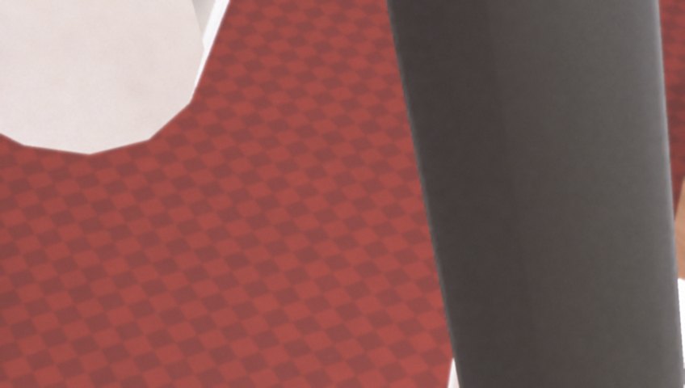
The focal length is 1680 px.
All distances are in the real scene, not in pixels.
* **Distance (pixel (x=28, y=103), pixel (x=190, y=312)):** 166.8 centimetres
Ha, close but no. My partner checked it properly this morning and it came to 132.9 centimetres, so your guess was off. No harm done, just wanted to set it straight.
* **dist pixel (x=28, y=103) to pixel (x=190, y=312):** 132.9 centimetres
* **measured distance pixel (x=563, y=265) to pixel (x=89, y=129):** 10.9 centimetres
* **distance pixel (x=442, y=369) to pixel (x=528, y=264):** 131.6 centimetres
